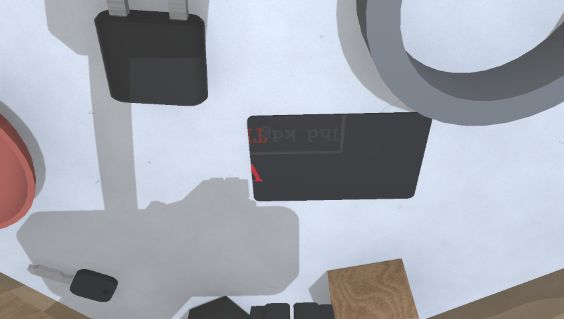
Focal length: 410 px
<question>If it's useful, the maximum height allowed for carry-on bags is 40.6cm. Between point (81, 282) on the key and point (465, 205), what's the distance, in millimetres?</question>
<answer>238 mm</answer>
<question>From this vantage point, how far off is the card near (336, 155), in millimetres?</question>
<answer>202 mm</answer>
